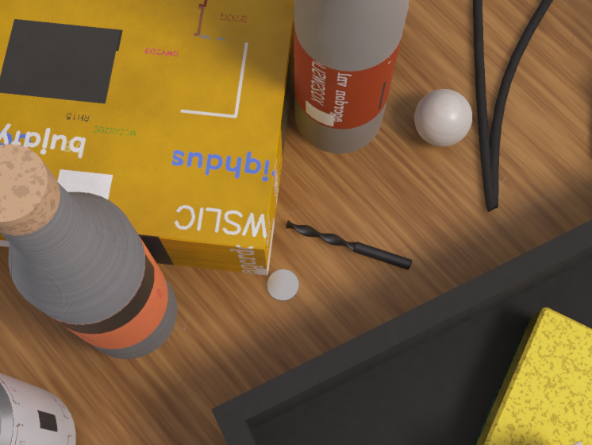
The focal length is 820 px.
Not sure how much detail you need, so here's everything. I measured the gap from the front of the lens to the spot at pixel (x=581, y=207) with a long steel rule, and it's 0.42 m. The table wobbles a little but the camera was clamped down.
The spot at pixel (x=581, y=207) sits 0.42 m from the camera.
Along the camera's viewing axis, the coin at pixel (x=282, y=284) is 0.406 m out.
